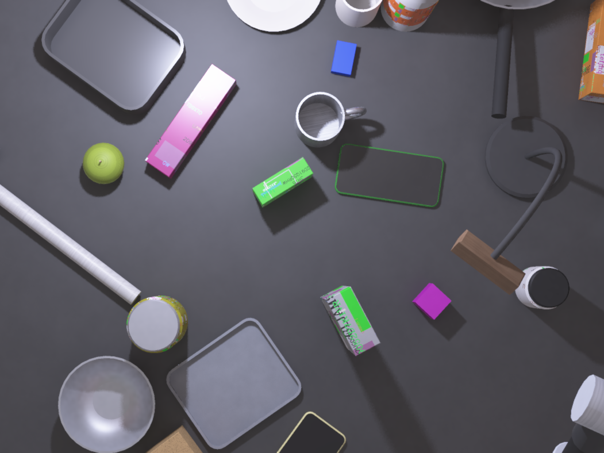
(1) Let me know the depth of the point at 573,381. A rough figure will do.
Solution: about 1.8 meters
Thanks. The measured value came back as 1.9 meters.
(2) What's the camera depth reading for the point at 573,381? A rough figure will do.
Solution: 1.9 meters
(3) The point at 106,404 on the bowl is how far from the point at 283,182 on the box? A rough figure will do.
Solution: about 0.5 meters
